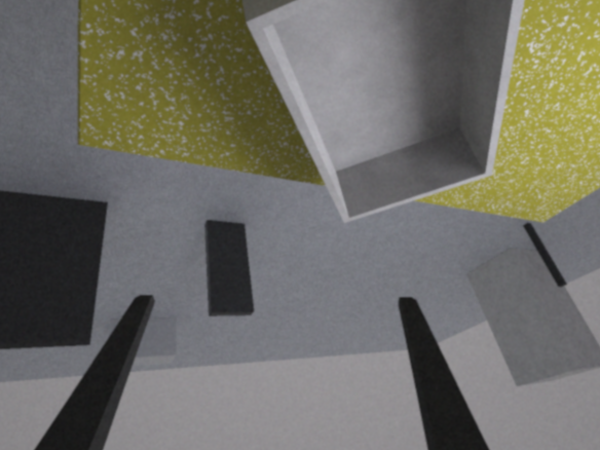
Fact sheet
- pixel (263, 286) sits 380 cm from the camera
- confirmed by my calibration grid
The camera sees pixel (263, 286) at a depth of 380 cm.
